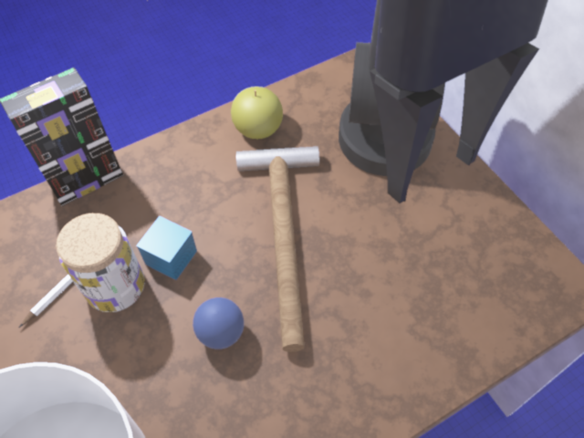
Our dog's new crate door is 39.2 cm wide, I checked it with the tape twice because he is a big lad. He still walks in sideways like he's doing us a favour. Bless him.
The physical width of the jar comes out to 6.9 cm.
